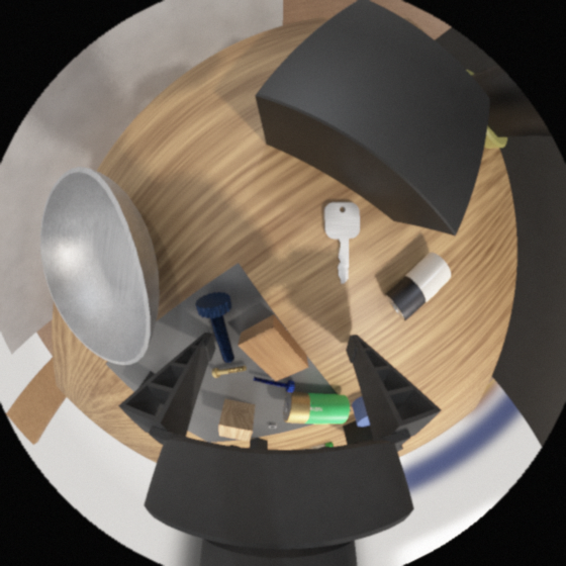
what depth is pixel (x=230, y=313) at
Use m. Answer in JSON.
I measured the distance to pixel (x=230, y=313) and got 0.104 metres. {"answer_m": 0.104}
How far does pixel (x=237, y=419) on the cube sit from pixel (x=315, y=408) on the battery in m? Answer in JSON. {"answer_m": 0.063}
